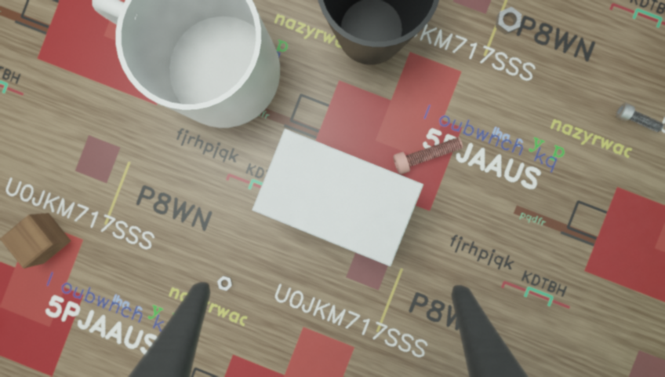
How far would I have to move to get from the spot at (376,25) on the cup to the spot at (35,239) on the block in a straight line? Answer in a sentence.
The Euclidean distance from the spot at (376,25) on the cup to the spot at (35,239) on the block measures 11.7 inches.
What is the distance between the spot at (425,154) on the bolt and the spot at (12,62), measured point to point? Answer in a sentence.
From the spot at (425,154) on the bolt to the spot at (12,62) it is 12.9 inches.
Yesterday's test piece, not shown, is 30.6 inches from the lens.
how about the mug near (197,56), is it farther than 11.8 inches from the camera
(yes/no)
Yes
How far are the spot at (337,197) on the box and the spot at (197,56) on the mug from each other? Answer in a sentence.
As the crow flies, the spot at (337,197) on the box to the spot at (197,56) on the mug is 6.9 inches.
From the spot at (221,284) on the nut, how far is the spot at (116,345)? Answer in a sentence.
From the spot at (221,284) on the nut to the spot at (116,345) it is 3.8 inches.
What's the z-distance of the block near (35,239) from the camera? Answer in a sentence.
Seen from the camera, the block near (35,239) lies at a depth of 14.7 inches.
